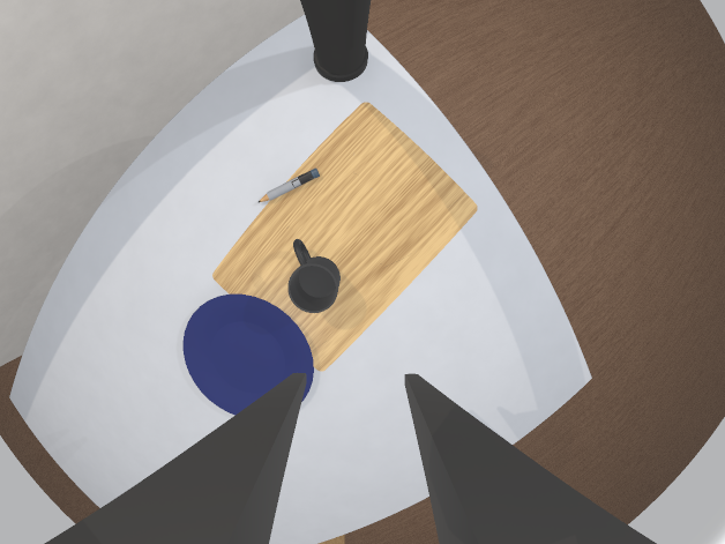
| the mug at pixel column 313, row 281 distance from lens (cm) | 49.8 |
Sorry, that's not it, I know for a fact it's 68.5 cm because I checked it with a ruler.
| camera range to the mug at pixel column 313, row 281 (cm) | 68.5 |
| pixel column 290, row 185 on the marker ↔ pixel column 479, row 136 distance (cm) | 137.5 |
